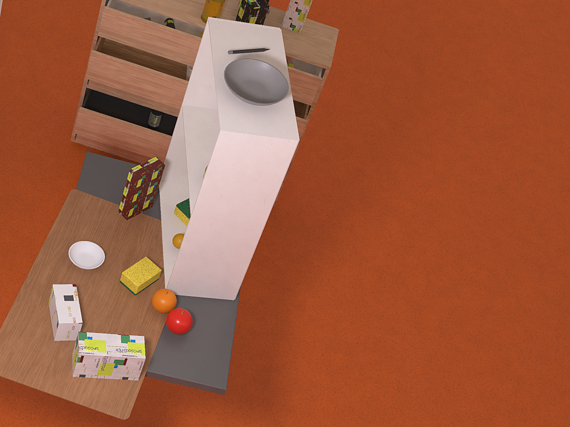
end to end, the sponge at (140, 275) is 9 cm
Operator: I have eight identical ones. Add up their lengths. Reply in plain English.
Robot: That comes to 72 cm.
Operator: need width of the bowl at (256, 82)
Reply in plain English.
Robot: 14 cm wide.
